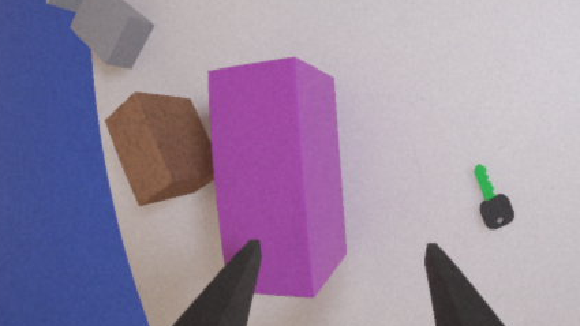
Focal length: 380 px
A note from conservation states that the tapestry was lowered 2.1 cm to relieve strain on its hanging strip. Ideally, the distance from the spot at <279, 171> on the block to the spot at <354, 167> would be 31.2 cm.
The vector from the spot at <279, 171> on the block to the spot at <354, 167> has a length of 7.5 cm.
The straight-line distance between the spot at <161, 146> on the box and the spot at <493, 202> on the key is 19.6 cm.
